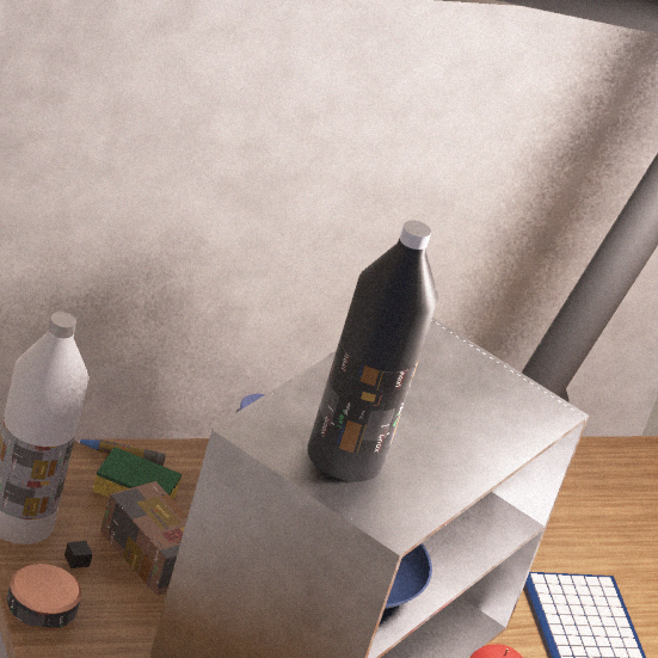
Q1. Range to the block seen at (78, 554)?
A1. ~3.23 metres

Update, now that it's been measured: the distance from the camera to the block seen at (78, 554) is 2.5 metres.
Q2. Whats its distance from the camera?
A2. 2.5 metres

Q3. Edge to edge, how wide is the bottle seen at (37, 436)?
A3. ~0.07 metres

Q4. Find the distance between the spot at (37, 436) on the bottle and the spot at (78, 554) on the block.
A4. ~0.13 metres

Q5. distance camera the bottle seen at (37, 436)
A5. ~2.44 metres

